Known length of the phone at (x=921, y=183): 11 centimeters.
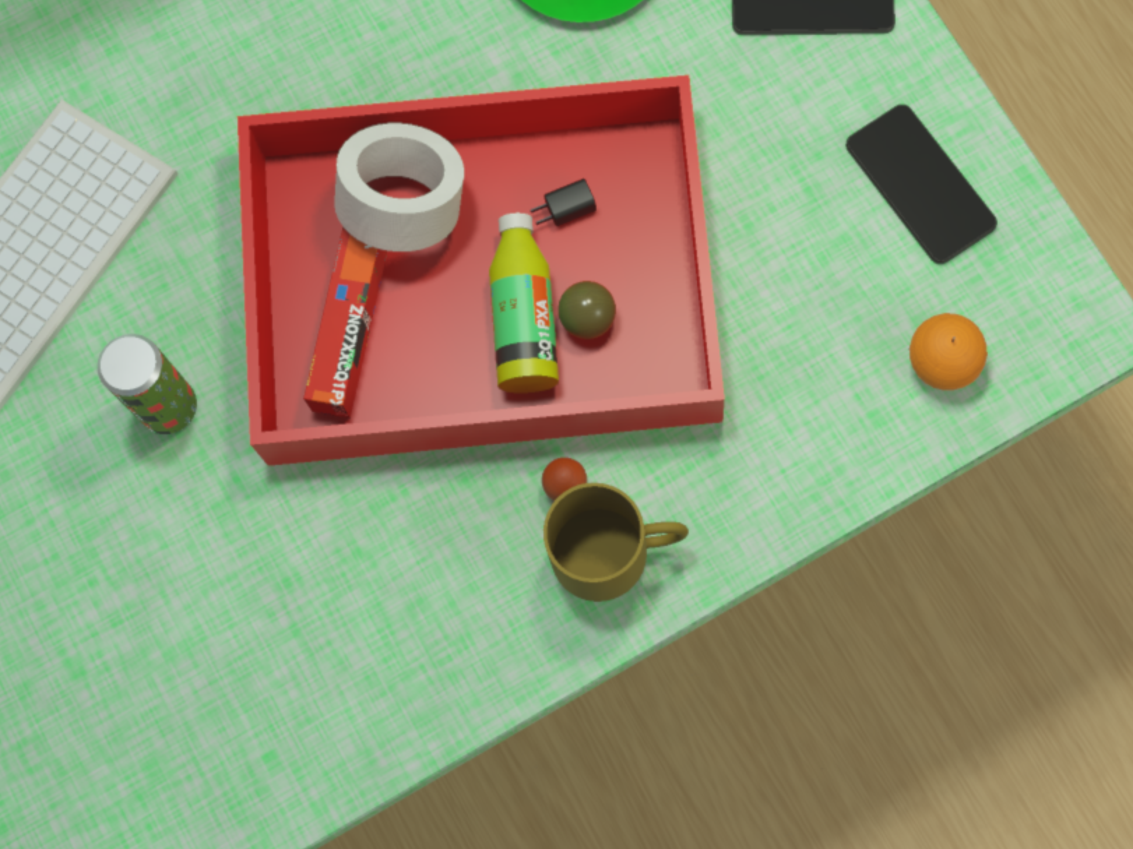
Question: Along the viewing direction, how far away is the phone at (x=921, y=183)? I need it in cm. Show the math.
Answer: Real size = 11.0 cm, as given
Opposite edges: (872, 120), (969, 246)
Size in pixels = √((969 - 872)² + (246 - 120)²) = 159 px
Focal length ≈ 2030 px
Depth = focal length · real size / size in pixels = 2030 · 11.0 / 159 = 140.4 cm
